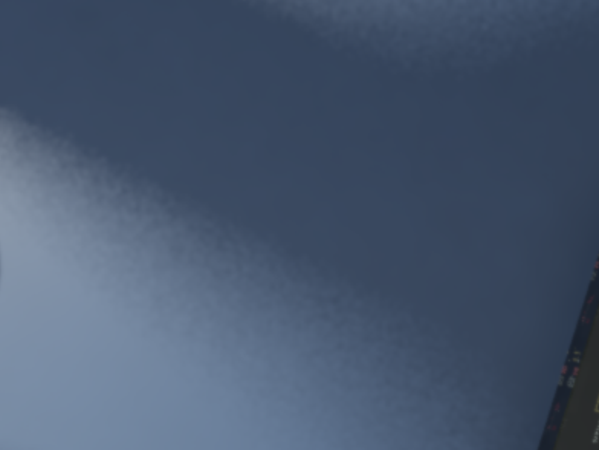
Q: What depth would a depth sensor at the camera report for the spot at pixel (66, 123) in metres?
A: 1.41m.
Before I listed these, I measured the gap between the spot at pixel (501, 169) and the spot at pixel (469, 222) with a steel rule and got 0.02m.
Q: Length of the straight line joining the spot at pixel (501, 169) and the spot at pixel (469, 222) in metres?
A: It's 0.02m.
